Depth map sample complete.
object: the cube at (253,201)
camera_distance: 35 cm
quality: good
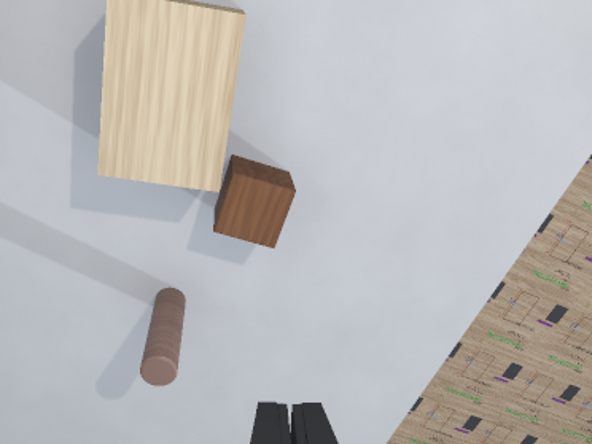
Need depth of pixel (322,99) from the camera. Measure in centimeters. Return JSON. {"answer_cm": 37.3}
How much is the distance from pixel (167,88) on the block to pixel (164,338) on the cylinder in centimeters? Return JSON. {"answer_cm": 15.5}
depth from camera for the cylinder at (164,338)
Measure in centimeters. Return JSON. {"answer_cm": 35.1}
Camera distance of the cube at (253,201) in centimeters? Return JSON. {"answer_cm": 35}
